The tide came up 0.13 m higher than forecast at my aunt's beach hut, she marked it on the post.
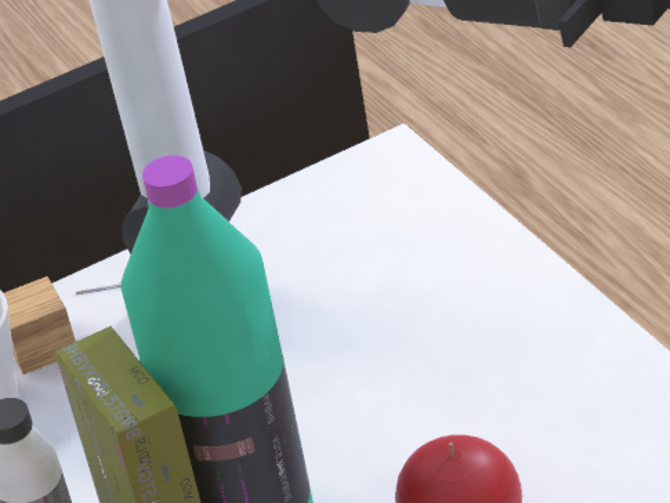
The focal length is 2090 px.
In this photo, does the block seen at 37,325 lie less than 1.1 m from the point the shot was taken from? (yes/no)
No.
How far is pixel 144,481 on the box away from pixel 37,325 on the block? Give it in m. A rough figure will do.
0.3 m.
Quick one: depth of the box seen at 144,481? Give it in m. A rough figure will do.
1.3 m.
